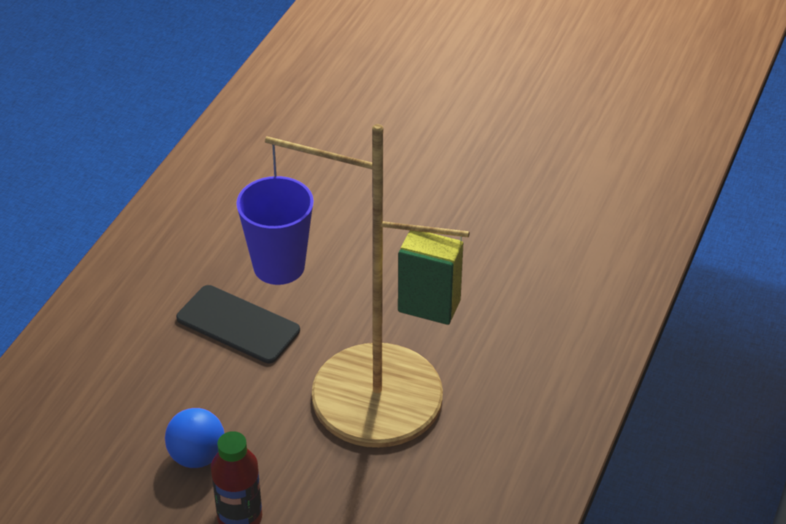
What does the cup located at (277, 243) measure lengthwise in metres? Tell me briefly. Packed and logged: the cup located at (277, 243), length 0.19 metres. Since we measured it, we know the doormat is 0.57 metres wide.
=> 0.19 metres end to end.
